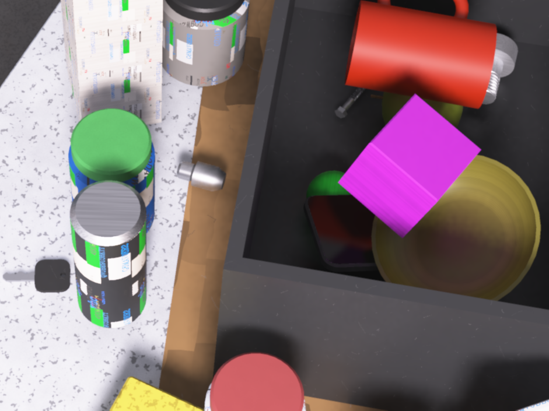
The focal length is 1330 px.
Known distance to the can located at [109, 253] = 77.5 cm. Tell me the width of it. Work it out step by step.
Depth = 77.5 cm (given)
Opposite edges: (73, 254), (146, 254)
Span in pixels = 146 − 73 = 73 px
Actual span = depth × span in pixels ÷ focal length = 77.5 × 73 ÷ 1330 = 4.3 cm
